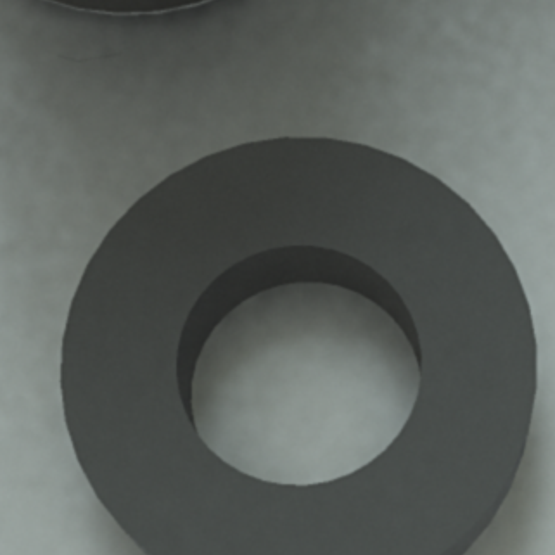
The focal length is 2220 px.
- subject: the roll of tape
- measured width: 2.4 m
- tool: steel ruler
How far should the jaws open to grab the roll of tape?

I think there's been a mix-up: it looks like 2.4 inches, not 2.4 m.

